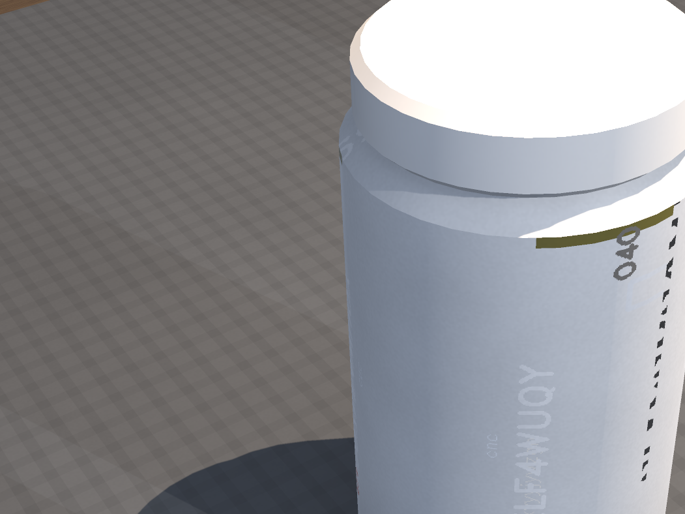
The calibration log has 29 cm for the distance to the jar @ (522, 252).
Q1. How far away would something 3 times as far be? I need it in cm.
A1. That comes to 87 cm.

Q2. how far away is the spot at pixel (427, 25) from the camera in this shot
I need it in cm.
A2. The depth is 31.7 cm.

